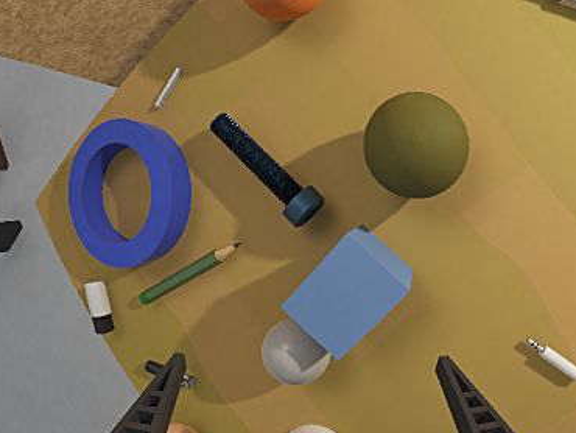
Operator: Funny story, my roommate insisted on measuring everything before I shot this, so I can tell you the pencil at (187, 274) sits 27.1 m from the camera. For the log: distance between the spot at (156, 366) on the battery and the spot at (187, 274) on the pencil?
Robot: 9cm
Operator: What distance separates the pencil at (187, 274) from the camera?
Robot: Roughly 27.1cm. The 27.1 m figure must have the wrong number or unit.
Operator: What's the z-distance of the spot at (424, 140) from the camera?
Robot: Estimated at 16.8cm.
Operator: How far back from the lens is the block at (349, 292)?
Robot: About 19cm.
